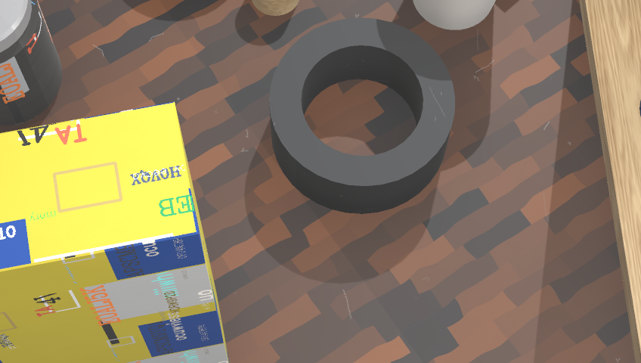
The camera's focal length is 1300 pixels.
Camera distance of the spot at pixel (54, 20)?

88 cm

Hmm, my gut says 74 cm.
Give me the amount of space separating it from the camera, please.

88 cm

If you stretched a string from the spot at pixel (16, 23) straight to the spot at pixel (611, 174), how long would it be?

38 cm

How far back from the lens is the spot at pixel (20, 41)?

77 cm

